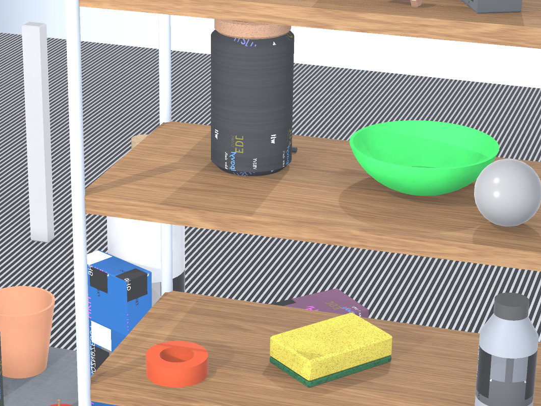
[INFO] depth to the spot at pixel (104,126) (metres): 5.5
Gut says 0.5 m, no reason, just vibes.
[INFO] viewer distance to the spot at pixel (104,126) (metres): 5.5
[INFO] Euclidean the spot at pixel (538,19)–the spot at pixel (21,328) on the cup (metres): 0.8
